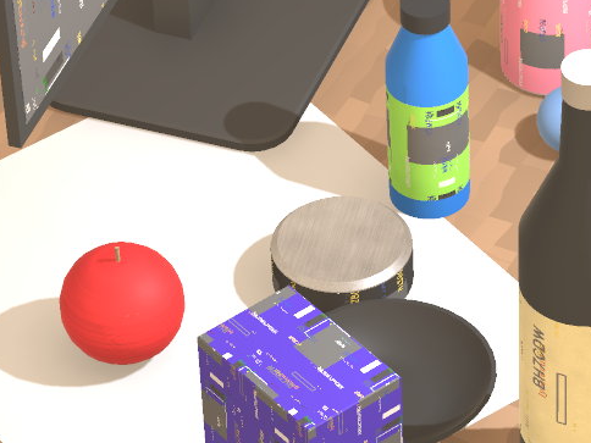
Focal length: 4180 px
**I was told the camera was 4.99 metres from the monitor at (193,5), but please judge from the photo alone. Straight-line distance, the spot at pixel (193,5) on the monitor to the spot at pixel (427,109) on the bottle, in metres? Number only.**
0.23

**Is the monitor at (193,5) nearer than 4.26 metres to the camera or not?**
Yes.

